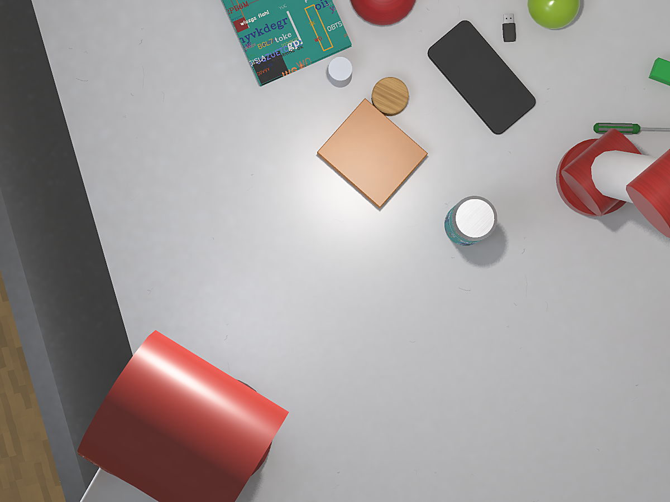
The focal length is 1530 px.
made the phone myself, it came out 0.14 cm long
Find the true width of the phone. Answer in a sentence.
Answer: I'd put it at 0.07 meters.
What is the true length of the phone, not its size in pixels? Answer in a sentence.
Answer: That 0.14 cm doesn't fit this picture. I'd estimate 0.14 meters.
